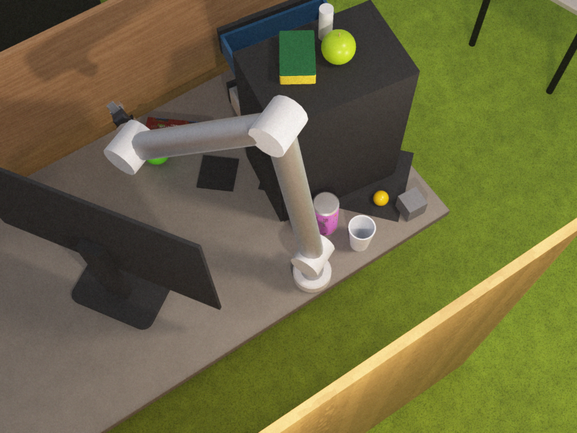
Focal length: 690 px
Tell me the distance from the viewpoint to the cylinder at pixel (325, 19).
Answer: ~1.41 m.
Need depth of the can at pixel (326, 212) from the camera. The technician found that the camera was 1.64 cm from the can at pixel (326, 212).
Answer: That 1.64 cm doesn't fit this picture. I'd estimate 1.64 m.
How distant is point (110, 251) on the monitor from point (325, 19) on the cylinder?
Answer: ~0.66 m.
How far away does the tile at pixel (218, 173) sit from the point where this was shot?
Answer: ~1.82 m.
